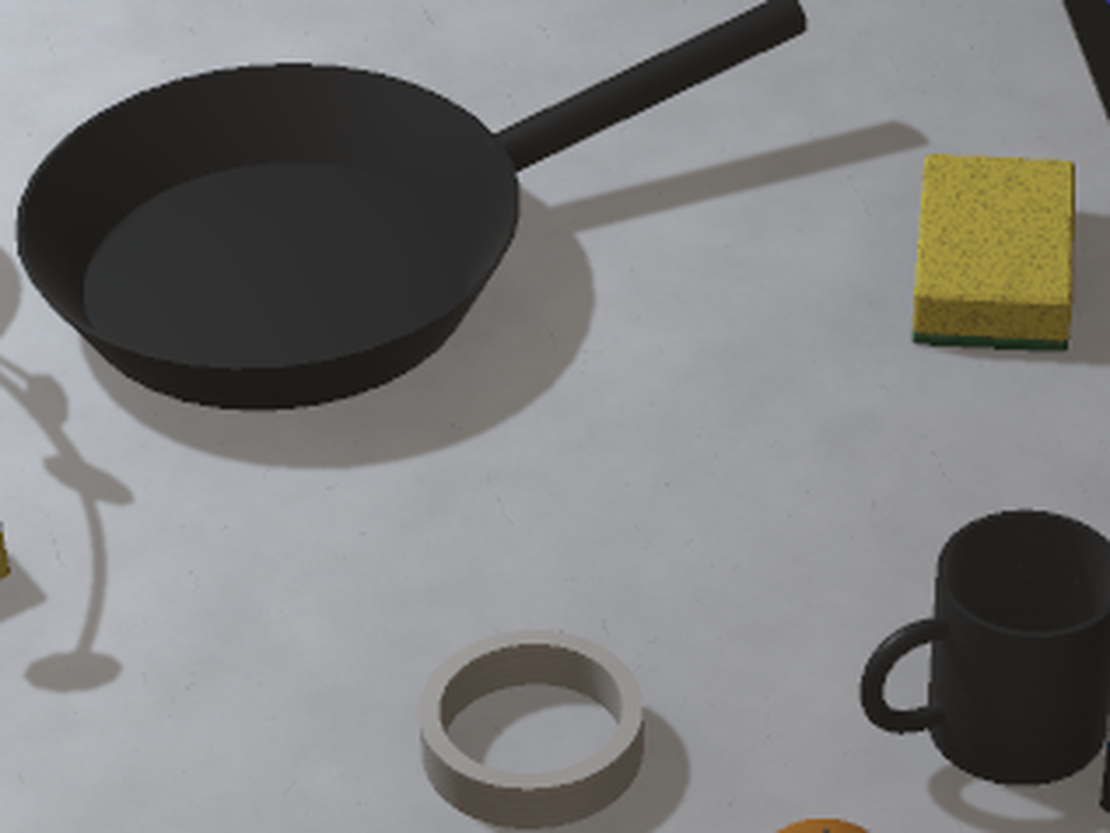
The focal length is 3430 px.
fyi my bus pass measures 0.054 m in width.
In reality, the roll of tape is 0.1 m wide.
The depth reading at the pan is 1.7 m.
